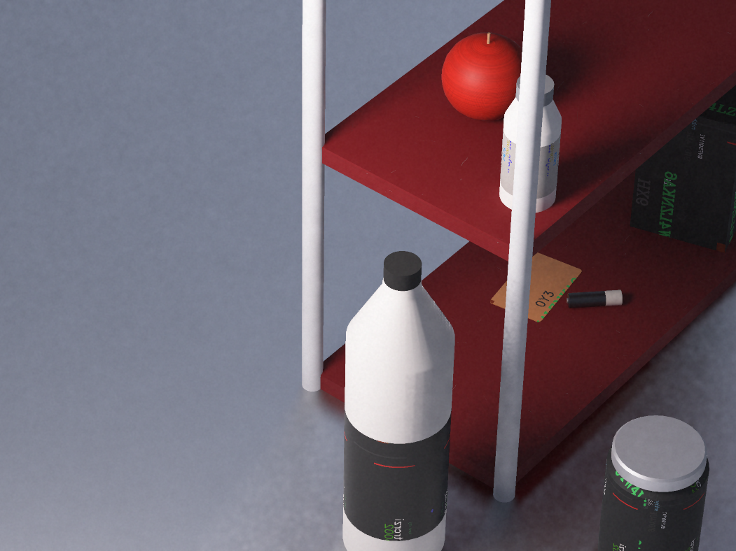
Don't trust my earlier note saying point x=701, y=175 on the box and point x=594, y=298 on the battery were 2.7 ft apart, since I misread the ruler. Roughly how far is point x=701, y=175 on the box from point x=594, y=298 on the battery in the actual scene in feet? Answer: About 0.5 ft
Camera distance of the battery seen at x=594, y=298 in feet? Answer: About 8.5 ft
